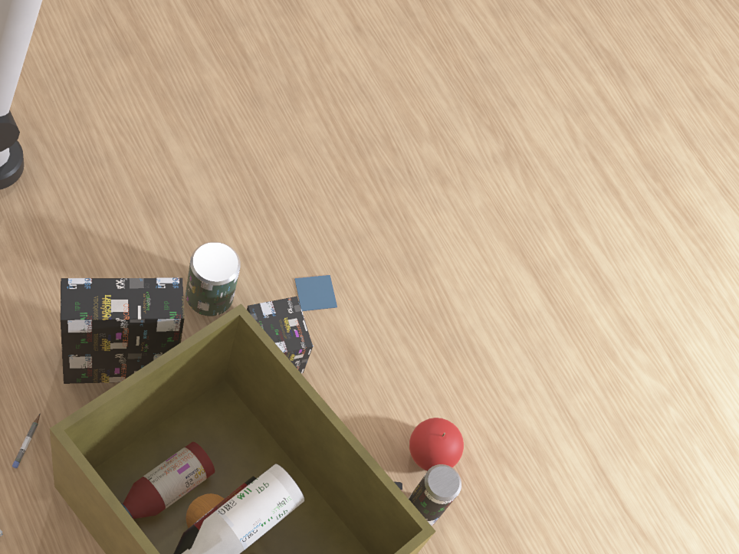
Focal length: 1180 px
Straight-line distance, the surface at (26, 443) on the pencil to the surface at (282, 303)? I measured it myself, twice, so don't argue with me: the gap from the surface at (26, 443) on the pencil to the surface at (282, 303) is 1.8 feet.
1.8 feet
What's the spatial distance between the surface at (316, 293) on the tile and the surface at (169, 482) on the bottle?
Roughly 1.8 feet
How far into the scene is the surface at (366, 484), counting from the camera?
Roughly 6.8 feet
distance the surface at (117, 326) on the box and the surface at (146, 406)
Roughly 0.5 feet
